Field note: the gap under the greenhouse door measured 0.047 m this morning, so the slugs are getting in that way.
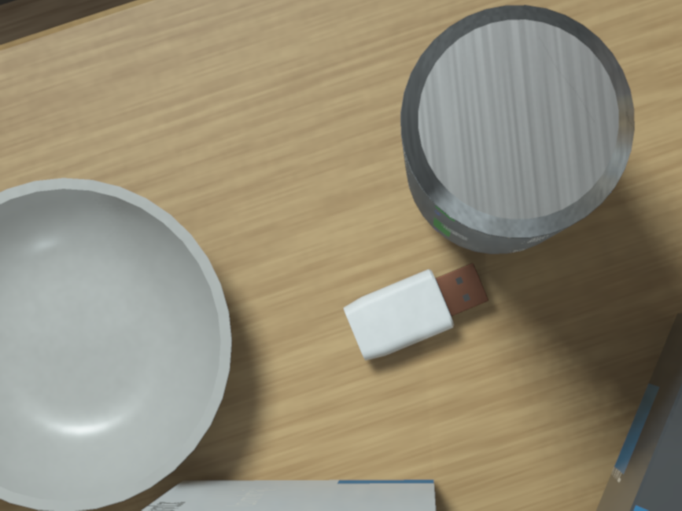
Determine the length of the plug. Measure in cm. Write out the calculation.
Depth ≈ 55.6 cm
Endpoints: (354, 334), (481, 281)
Span in pixels = sqrt((481 - 354)^2 + (334 - 281)^2) = 138 px
Focal length ≈ 1930 px
True span = depth * span in pixels / focal length = 55.6 * 138 / 1930 = 4.0 cm
